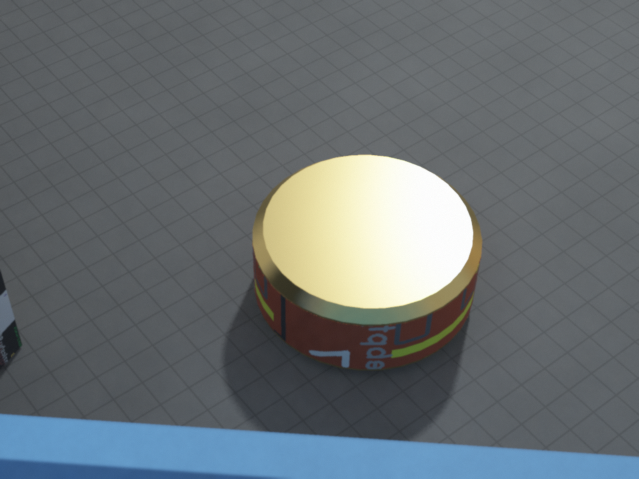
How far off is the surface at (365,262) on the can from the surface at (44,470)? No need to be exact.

About 22 cm.

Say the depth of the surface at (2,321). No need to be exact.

About 40 cm.

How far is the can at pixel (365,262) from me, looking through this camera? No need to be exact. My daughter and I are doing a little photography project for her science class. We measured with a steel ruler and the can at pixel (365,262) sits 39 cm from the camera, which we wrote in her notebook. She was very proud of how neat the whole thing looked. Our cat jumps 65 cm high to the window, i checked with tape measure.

39 cm.

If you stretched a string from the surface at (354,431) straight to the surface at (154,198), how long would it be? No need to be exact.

About 14 cm.

